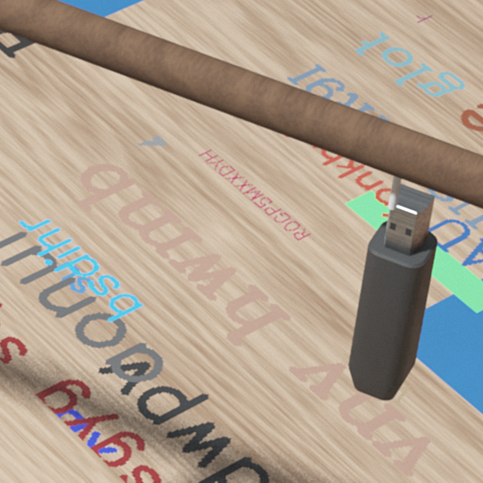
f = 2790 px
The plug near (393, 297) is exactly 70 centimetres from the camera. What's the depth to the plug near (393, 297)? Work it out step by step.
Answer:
Distance = 70.0 cm (as stated)
No estimate is needed, so the answer is 70.0 cm.
